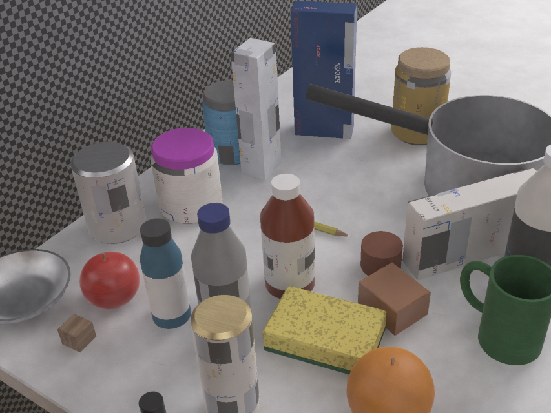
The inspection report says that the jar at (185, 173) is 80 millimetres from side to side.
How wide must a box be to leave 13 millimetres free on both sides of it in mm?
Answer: 106 millimetres
